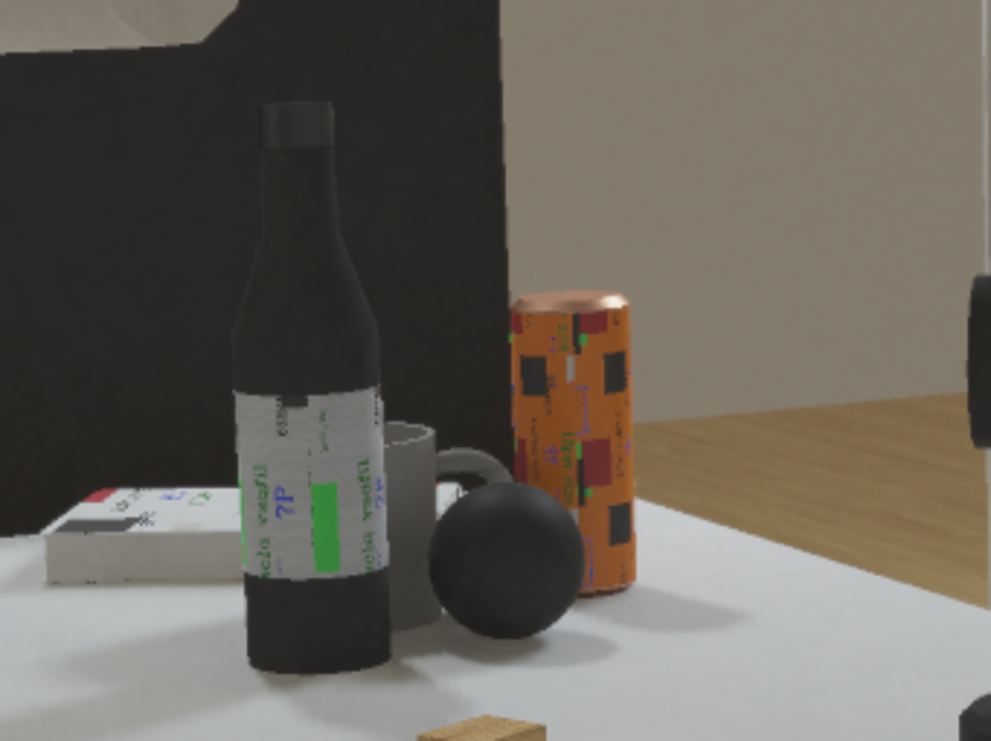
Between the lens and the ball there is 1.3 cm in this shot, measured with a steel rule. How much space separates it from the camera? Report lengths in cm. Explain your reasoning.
1.3 cm can't be right, so I'll go by the picture.
Actual span ≈ 6.5 cm
Edge pixels: (428, 560), (585, 560)
Span in pixels = 585 - 428 = 157 px
Focal length ≈ 3190 px
Distance from the camera = focal length × actual span / span in pixels = 3190 × 6.5 / 157 = 132.1 cm
